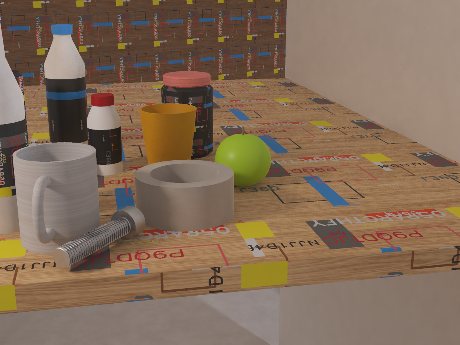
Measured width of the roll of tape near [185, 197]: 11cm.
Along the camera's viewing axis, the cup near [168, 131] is 87cm out.
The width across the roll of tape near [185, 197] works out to 11cm.
